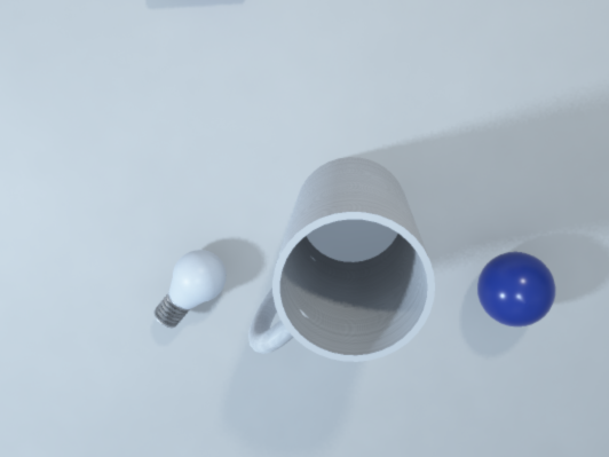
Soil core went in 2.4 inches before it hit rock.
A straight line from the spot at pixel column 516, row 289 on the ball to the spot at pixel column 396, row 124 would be 4.4 inches long.
